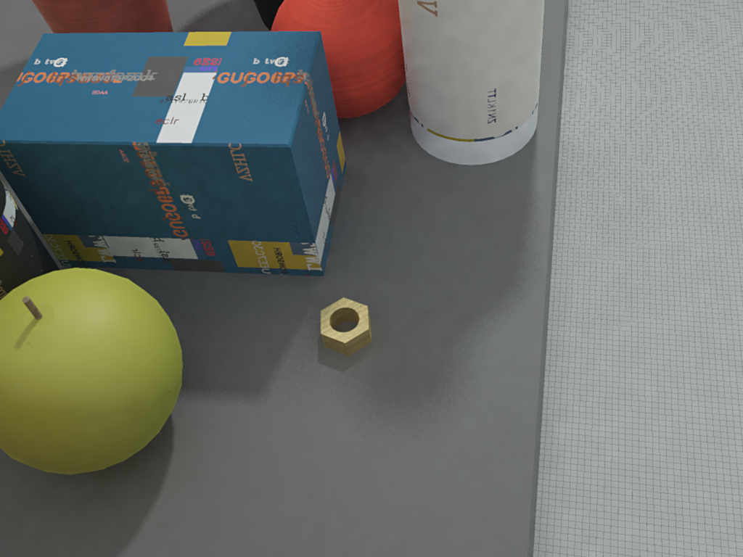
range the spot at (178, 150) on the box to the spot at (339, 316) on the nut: 9.3cm.
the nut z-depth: 35.3cm.
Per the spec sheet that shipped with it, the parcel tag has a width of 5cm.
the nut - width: 2cm.
